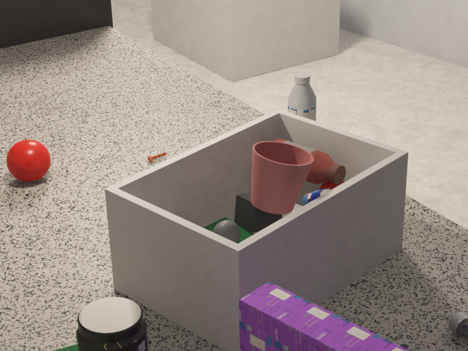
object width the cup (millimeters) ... 78
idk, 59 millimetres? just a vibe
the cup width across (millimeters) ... 78
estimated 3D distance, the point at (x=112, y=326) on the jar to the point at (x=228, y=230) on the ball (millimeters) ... 305
